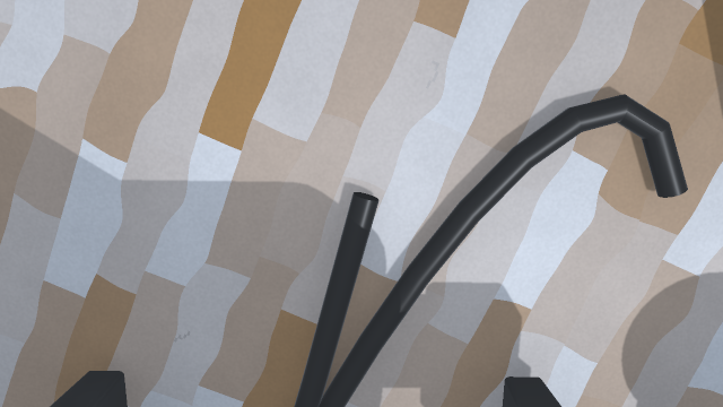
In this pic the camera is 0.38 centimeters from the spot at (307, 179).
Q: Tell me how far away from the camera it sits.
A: Roughly 11 centimeters. The 0.38 centimeters figure must have the wrong number or unit.
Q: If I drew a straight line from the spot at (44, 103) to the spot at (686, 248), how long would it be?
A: approximately 14 centimeters
